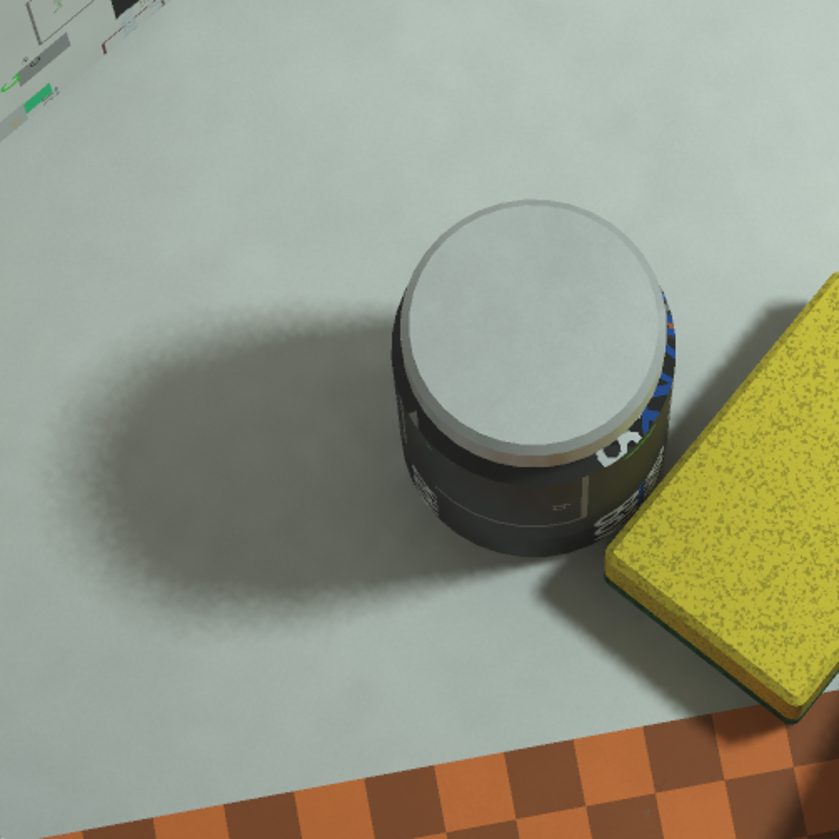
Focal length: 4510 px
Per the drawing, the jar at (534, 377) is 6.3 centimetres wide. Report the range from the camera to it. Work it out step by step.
True span = 6.3 cm, as given
Edge pixels: (394, 378), (673, 378)
Span in the image = 673 − 394 = 279 px
Distance from the camera = focal length × true span ÷ span in the image = 4510 × 6.3 ÷ 279 = 101.8 cm
